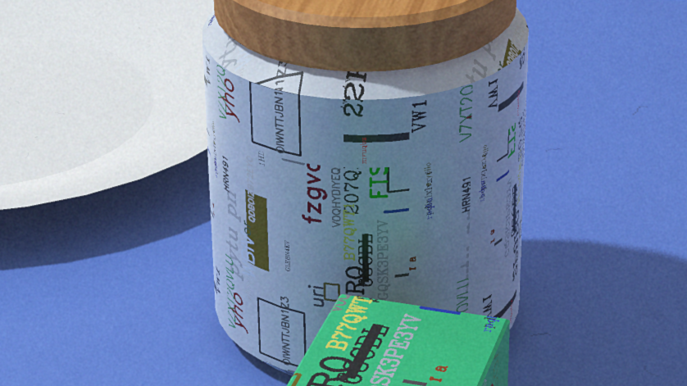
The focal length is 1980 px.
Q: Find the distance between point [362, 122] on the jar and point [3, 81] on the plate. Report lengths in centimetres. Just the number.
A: 24.8
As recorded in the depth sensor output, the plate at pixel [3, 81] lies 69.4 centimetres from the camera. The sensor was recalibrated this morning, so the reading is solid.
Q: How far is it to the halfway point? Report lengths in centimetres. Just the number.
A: 34.7
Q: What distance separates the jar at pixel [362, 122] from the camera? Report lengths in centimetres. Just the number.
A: 48.7
